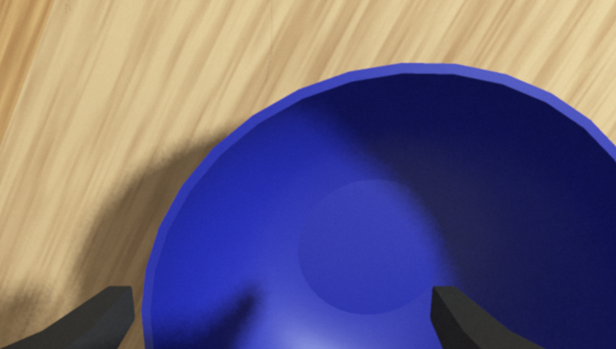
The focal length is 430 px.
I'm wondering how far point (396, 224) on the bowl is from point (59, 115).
~6.4 in
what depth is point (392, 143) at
~7.6 in
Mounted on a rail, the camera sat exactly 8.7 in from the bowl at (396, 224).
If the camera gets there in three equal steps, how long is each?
2.9 in
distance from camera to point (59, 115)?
~8 in
